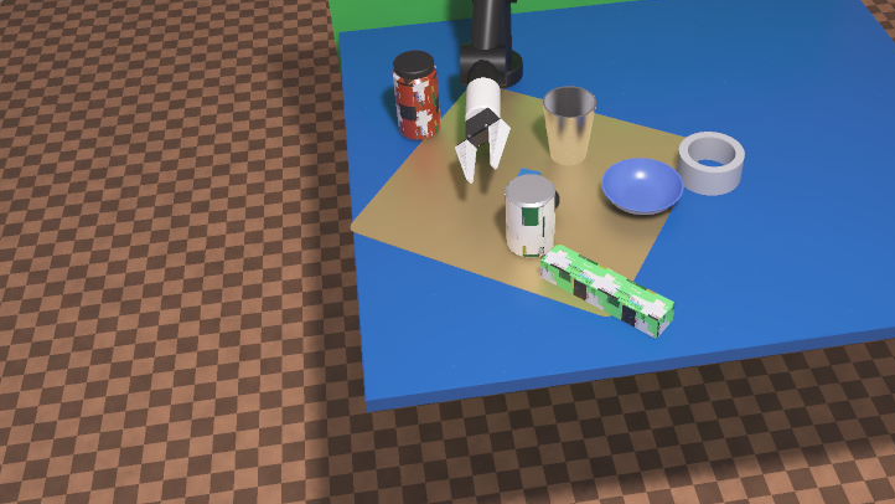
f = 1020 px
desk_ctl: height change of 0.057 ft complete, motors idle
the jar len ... 0.5 ft
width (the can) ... 0.2 ft
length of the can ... 0.4 ft
